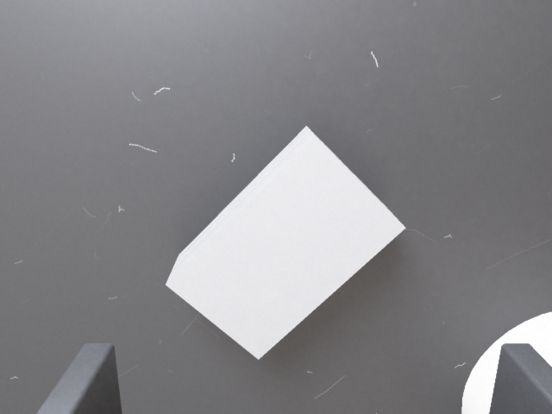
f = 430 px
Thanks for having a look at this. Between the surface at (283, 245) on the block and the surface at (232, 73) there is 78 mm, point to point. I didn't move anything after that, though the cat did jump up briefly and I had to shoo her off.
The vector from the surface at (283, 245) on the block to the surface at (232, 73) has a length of 78 mm.
